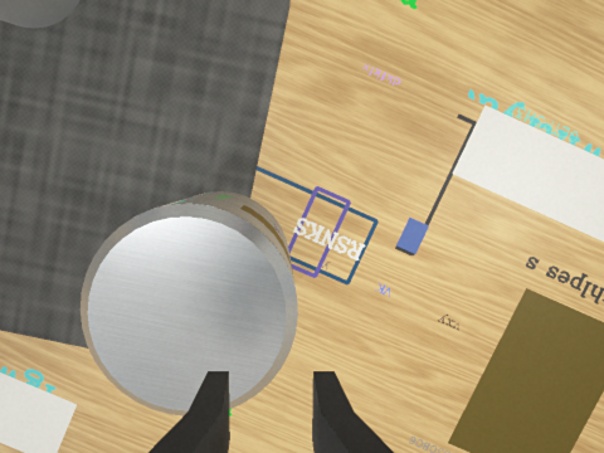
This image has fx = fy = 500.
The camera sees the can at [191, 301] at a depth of 164 mm.
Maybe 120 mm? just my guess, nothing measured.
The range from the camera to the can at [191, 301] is 164 mm.
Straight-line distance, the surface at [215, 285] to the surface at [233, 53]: 148 mm.
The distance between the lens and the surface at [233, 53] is 262 mm.
